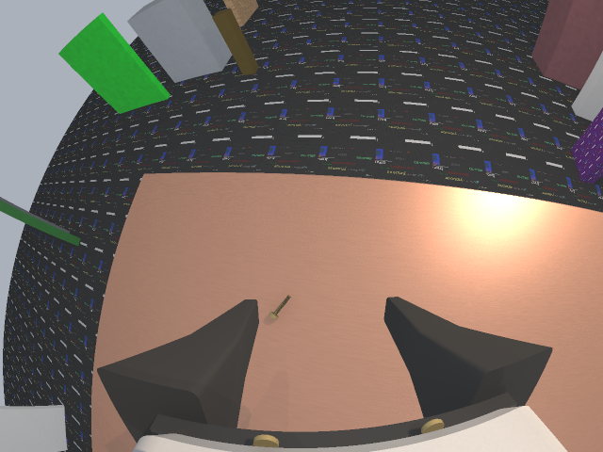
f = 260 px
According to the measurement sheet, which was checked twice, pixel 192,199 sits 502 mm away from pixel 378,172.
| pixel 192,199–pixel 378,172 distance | 502 mm |
